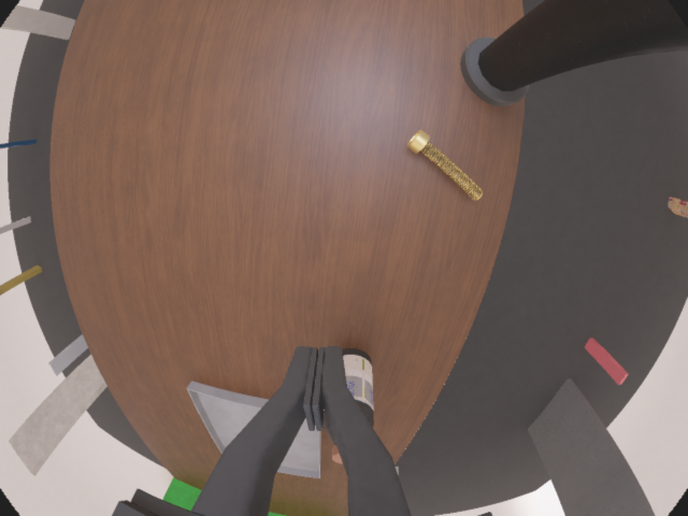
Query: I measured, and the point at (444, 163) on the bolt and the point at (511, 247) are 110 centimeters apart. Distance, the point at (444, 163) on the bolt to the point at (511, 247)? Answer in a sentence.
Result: Measured in 3D, the distance from the point at (444, 163) on the bolt to the point at (511, 247) is 110 centimeters.
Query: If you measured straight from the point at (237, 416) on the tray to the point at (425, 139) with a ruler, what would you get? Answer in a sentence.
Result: The segment joining the point at (237, 416) on the tray and the point at (425, 139) has a length of 59.7 centimeters.
